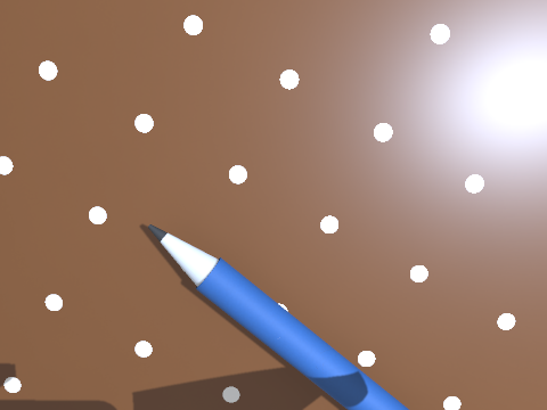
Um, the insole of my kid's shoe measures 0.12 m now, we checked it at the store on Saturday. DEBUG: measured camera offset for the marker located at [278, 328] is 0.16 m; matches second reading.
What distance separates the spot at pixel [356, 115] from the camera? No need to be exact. 0.16 m
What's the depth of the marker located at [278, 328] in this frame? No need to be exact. 0.16 m
